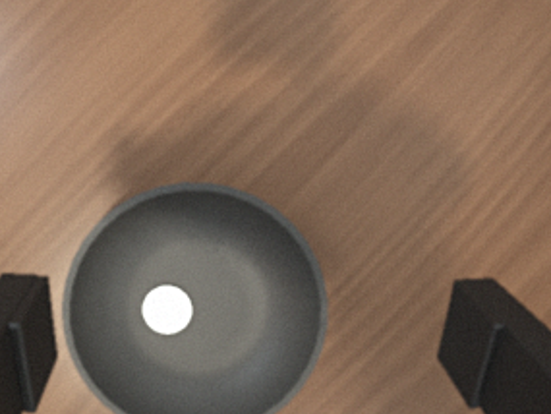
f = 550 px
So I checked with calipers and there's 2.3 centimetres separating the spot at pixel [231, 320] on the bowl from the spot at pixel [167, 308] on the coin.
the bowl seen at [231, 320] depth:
19.1 centimetres
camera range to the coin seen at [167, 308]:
18.6 centimetres
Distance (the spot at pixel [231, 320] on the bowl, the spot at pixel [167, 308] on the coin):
2.3 centimetres
